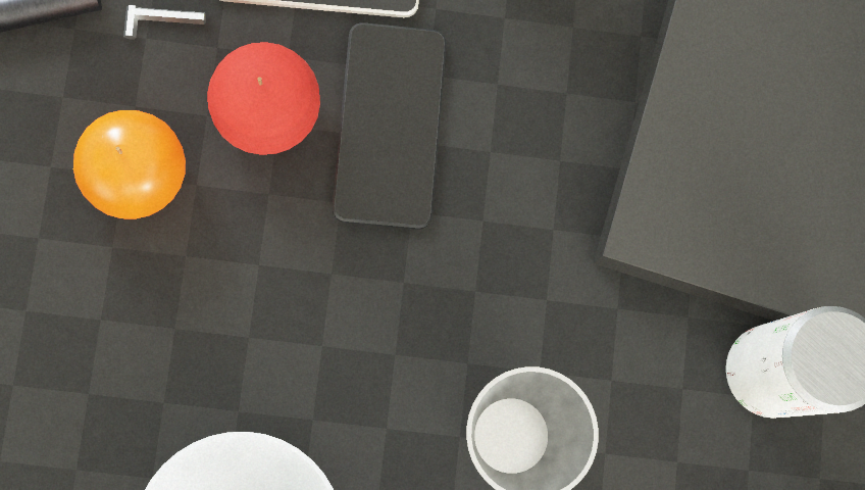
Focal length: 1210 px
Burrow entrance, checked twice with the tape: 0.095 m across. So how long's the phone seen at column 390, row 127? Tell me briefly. Around 0.147 m, longest side.
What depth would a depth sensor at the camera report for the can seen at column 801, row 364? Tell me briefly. 0.744 m, roughly.
